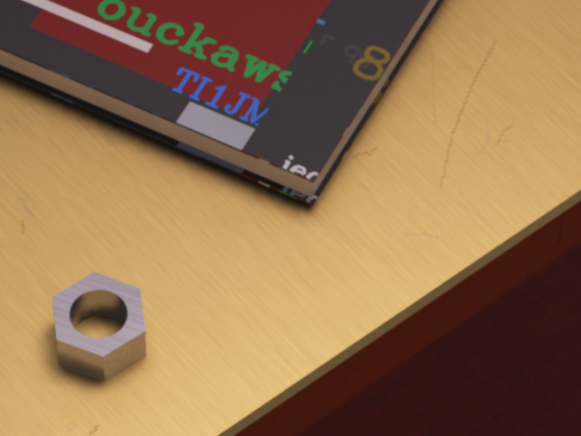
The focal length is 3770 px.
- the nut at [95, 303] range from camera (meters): 1.1
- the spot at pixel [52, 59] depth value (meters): 1.14
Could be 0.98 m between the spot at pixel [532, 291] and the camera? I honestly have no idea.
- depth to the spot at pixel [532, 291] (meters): 1.87
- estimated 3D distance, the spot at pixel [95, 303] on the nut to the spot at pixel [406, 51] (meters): 0.13
